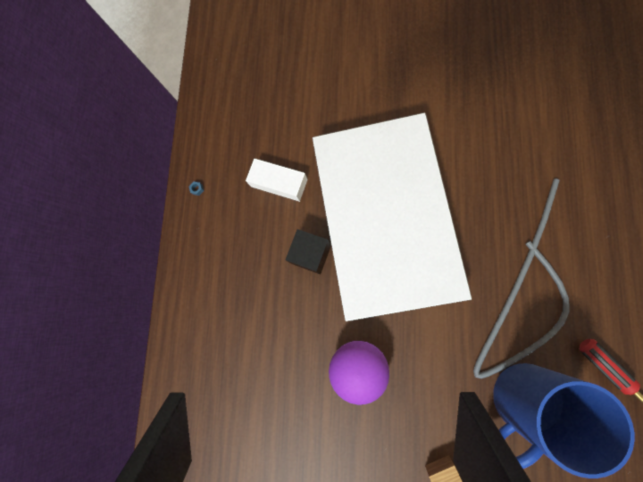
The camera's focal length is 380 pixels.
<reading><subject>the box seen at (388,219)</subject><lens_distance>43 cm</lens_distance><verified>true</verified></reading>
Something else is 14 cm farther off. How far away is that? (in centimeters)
57 cm

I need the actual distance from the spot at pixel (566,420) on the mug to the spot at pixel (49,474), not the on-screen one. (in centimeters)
around 77.3 cm

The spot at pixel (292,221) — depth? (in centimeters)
around 49.4 cm

